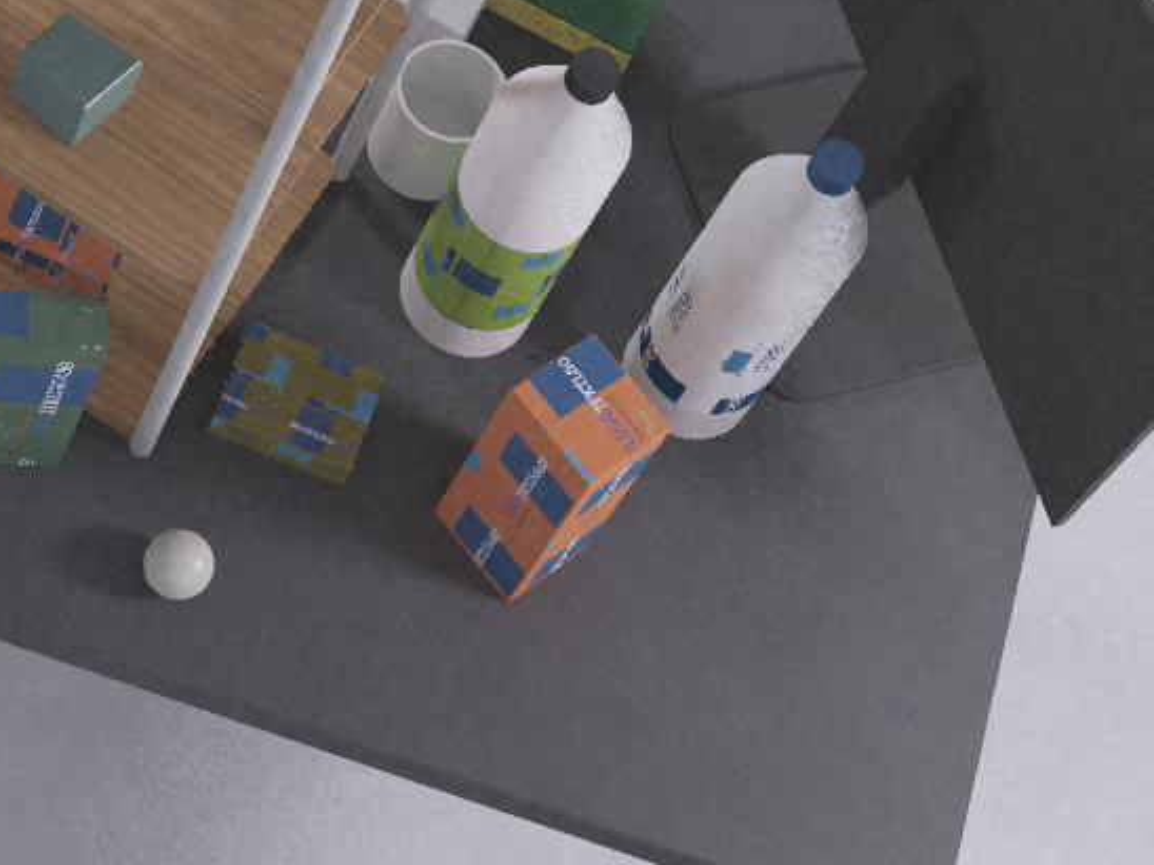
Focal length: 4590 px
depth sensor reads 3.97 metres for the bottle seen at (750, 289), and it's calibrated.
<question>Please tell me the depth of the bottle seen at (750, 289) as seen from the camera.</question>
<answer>3.97 metres</answer>
